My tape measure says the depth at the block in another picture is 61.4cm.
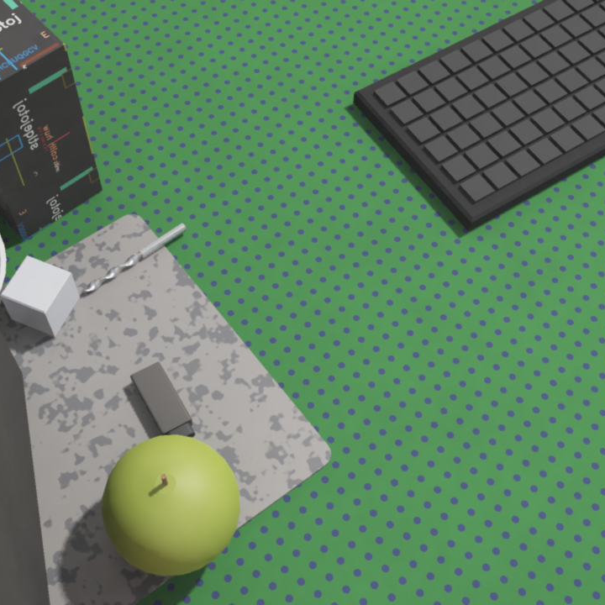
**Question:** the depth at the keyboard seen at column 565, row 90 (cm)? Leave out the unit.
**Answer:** 63.5

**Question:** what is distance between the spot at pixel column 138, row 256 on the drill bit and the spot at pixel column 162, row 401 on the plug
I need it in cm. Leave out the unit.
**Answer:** 10.4

